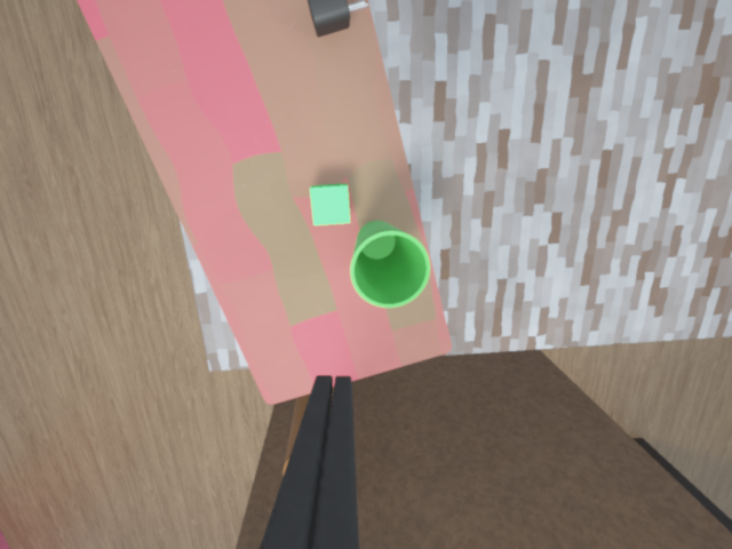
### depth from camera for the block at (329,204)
35.5 cm

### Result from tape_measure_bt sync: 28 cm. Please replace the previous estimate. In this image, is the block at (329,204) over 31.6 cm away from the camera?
no

